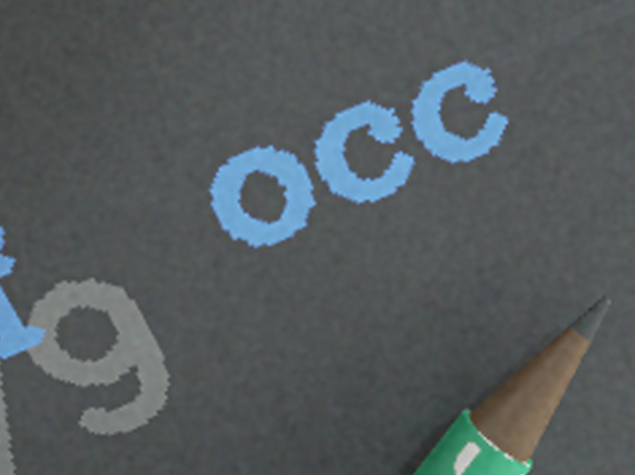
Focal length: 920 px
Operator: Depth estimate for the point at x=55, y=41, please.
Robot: 4.2 inches.
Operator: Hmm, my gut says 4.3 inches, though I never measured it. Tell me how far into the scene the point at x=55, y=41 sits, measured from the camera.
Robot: 4.2 inches.
